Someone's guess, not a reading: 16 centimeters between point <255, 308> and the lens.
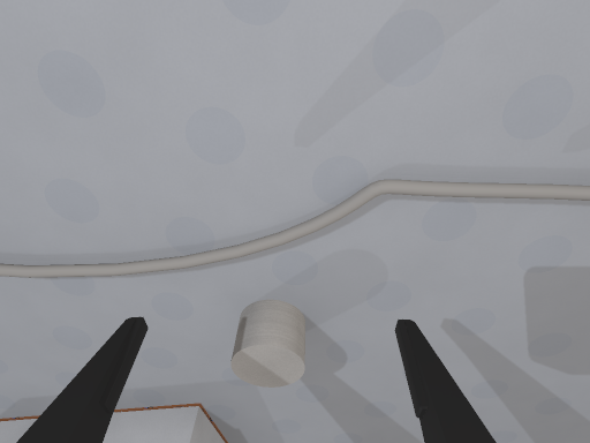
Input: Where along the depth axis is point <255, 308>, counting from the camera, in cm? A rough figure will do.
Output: 17 centimeters.
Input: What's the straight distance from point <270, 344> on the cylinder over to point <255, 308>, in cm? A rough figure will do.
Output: 2 centimeters.
